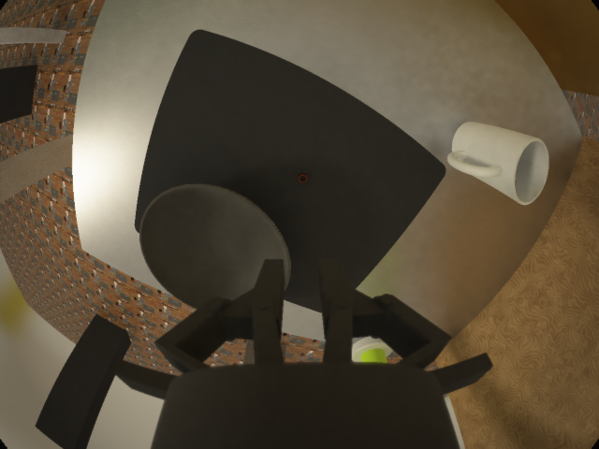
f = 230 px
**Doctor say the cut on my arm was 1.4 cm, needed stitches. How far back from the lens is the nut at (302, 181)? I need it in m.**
about 0.252 meters

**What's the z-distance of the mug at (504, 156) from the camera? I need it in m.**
about 0.145 meters

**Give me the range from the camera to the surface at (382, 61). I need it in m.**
about 0.189 meters

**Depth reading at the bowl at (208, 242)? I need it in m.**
about 0.292 meters

